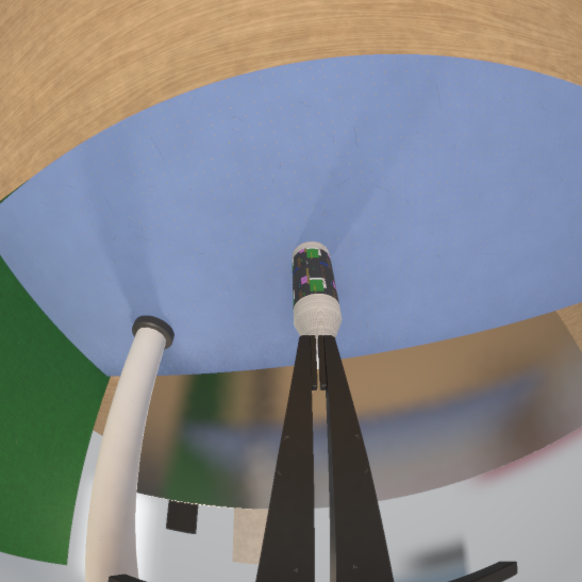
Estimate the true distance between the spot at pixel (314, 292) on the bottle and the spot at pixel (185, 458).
70.8 cm
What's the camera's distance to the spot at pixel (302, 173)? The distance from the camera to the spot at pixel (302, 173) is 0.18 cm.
Roughly 32.8 cm. The 0.18 cm figure must have the wrong number or unit.
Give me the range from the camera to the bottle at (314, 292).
32 cm
